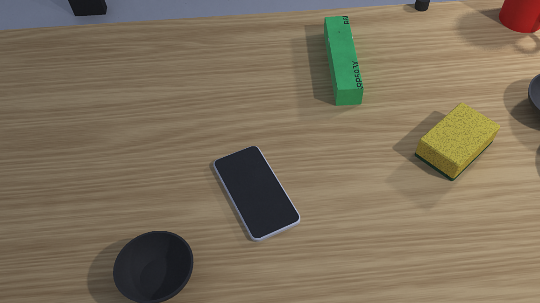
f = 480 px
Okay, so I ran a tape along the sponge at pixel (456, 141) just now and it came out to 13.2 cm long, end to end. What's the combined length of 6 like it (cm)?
79.2 centimetres

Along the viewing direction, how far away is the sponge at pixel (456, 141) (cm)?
79.9 centimetres

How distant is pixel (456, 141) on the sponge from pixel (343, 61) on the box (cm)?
26.9 centimetres

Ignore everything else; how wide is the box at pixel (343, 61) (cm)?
5.6 centimetres

